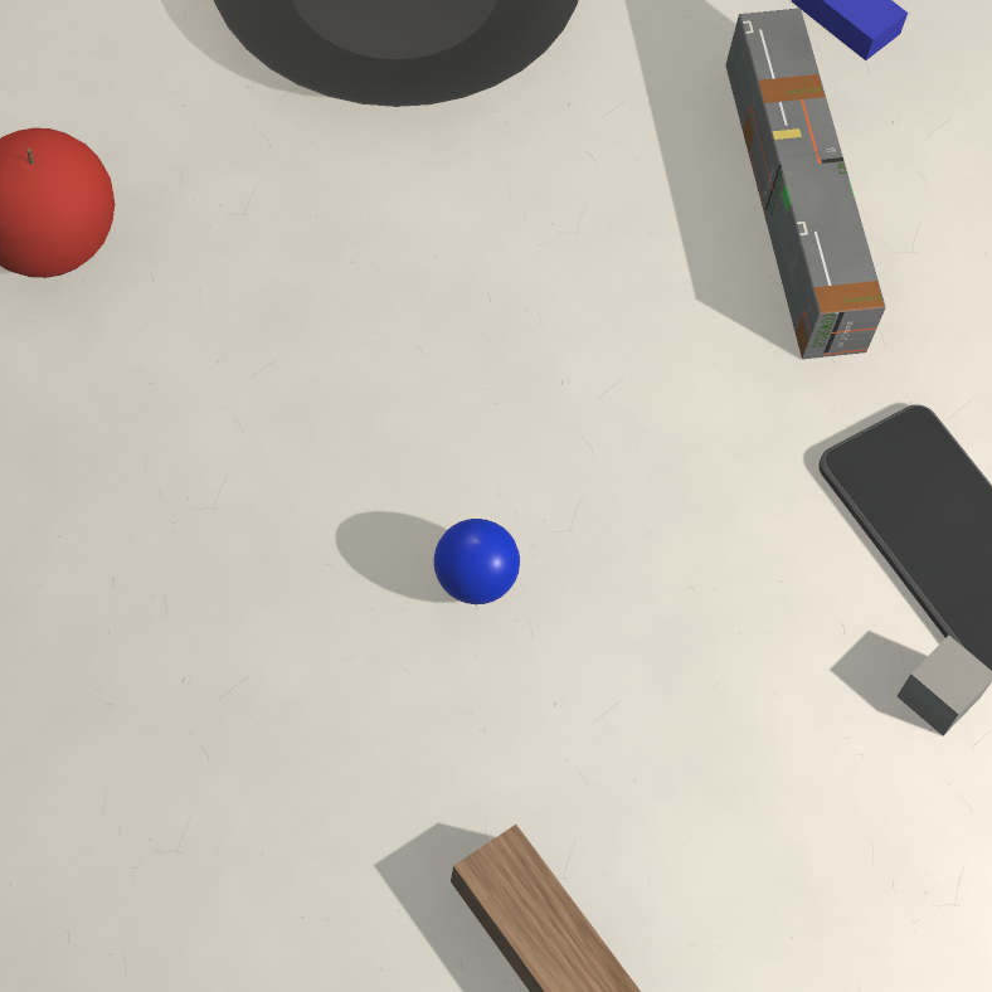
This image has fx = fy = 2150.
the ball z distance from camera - 105 cm
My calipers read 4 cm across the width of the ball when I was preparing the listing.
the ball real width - 4 cm
